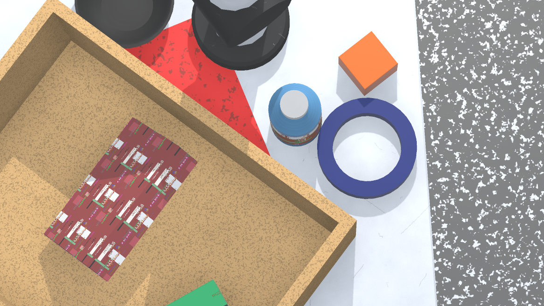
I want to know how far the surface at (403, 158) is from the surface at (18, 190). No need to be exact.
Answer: about 0.4 m
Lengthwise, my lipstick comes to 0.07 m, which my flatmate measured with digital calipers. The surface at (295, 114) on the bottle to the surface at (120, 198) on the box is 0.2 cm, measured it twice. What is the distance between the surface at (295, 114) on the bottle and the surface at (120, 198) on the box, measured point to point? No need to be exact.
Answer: About 0.2 m, going by the photo. Is 0.2 cm a typo?
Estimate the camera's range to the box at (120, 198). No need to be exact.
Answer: about 2.5 m
